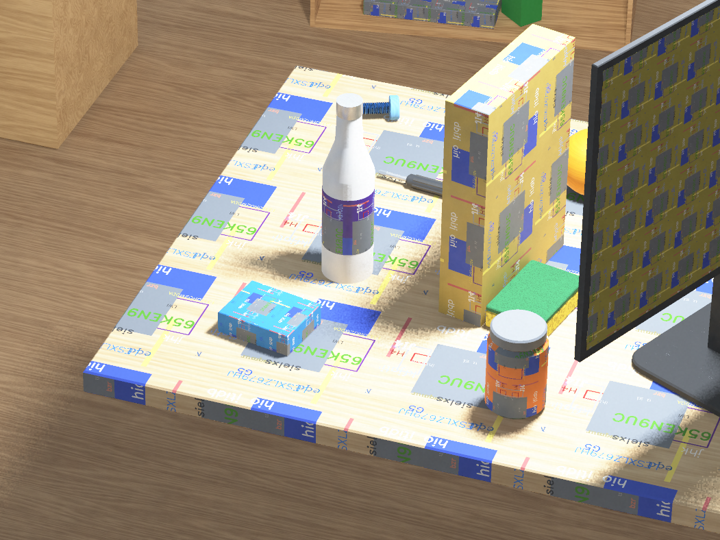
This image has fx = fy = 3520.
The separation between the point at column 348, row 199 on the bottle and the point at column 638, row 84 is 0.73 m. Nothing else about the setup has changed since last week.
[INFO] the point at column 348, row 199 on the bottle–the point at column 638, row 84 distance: 0.73 m
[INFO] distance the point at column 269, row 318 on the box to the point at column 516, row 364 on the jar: 0.43 m
